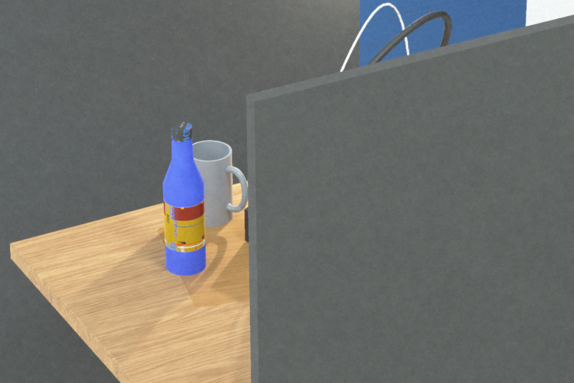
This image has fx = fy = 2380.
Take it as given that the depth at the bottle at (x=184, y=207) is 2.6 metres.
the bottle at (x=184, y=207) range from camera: 2.6 metres
